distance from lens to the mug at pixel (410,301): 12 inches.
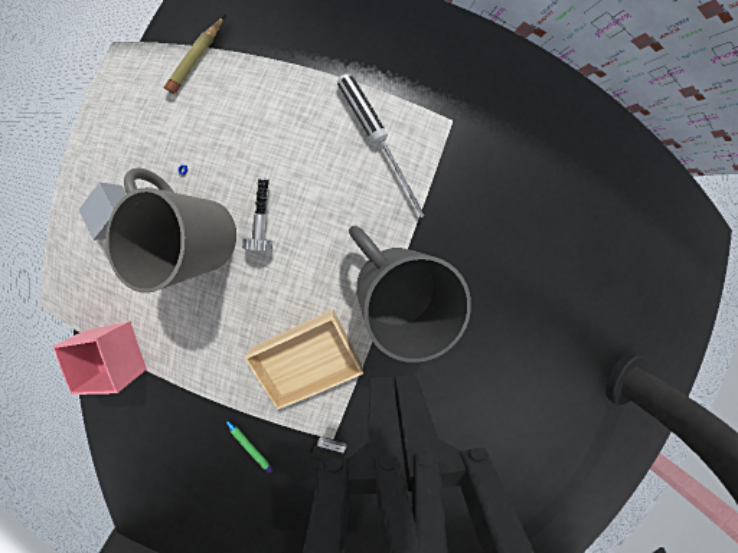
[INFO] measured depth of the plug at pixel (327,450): 12 inches
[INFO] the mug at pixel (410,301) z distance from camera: 12 inches
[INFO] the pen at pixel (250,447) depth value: 12 inches
